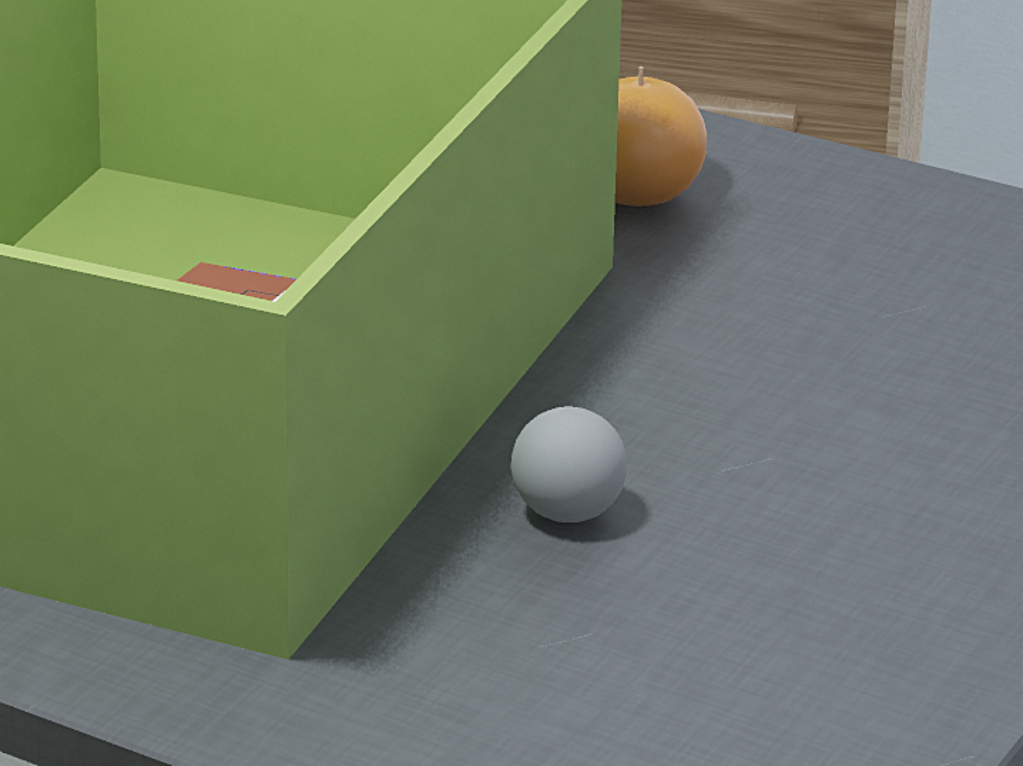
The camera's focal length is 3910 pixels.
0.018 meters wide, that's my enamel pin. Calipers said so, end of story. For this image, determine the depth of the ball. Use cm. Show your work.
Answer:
Physical span ~ 5.1 cm
Opposite edges: (512, 464), (626, 464)
Span in pixels = 626 - 512 = 114 px
Distance from the camera = focal length * physical span / span in pixels = 3910 * 5.1 / 114 = 174.9 cm
